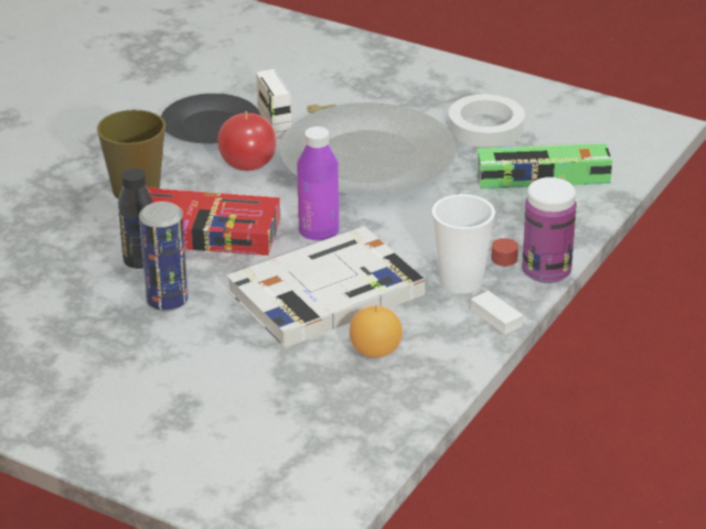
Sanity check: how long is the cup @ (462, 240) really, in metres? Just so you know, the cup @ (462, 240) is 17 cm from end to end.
0.17

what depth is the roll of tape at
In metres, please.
3.76

